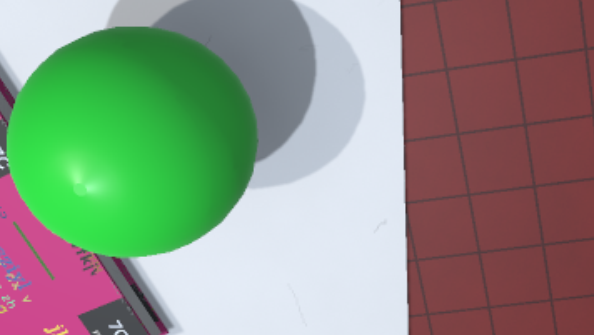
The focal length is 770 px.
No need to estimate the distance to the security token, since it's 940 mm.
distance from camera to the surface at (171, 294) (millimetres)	300
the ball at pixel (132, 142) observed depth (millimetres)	206
